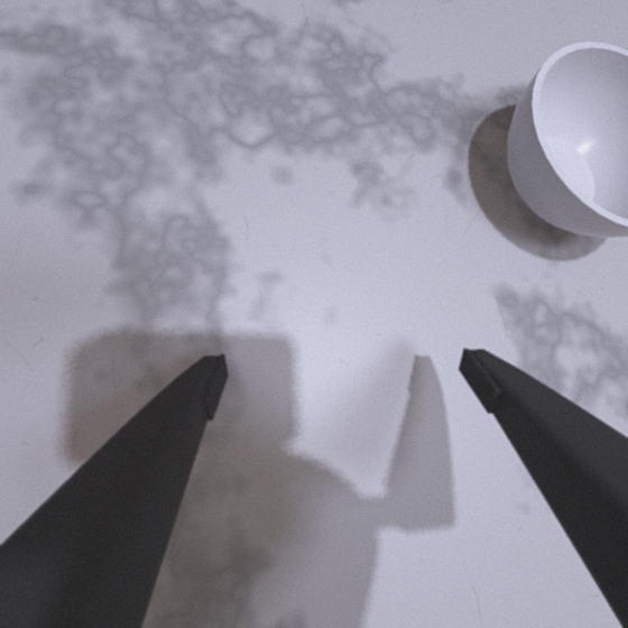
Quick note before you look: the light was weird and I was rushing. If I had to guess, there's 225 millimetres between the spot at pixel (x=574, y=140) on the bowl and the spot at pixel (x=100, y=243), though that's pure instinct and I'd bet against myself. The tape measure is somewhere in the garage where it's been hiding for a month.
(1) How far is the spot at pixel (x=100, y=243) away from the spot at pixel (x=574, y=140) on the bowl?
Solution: ~224 millimetres
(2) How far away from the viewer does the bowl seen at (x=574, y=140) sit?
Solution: ~159 millimetres
